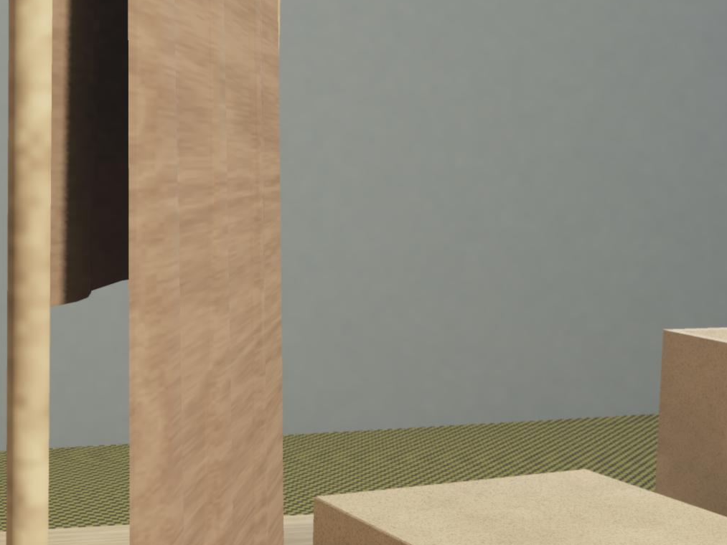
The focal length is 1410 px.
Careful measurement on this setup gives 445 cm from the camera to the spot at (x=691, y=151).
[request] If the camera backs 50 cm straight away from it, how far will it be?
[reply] 495 cm
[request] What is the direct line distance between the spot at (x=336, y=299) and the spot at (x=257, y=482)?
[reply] ~366 cm
